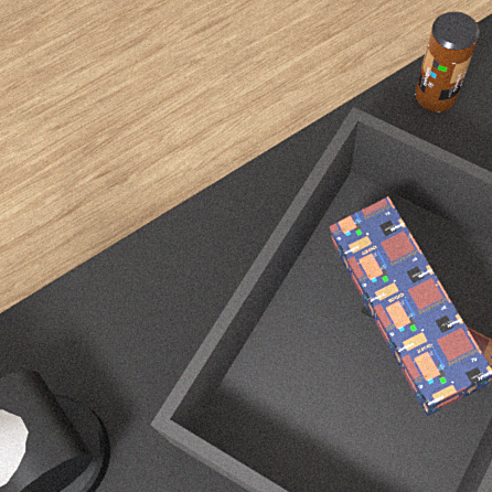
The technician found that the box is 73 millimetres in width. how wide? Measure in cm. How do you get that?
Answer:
Real span = 7.3 cm (as stated)
So the width is 7.3 cm.
